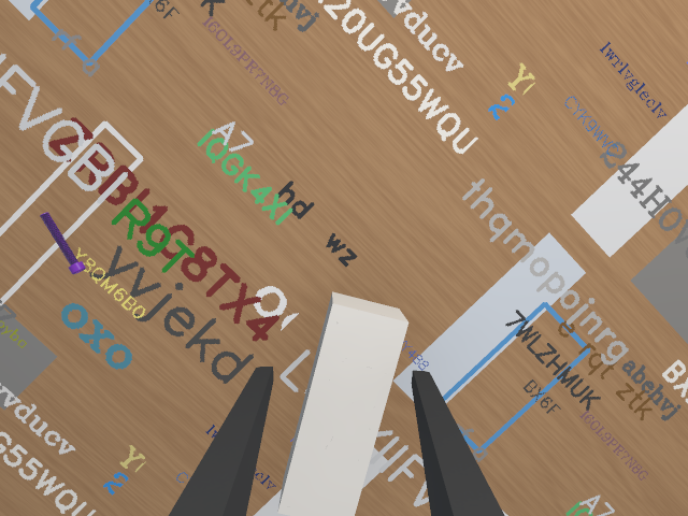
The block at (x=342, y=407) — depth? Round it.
15 centimetres.
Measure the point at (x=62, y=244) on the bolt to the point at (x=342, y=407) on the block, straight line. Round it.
I'd say 11 centimetres.
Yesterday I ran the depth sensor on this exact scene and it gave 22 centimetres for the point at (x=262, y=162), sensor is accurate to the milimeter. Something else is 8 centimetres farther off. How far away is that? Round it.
That comes to 30 centimetres.
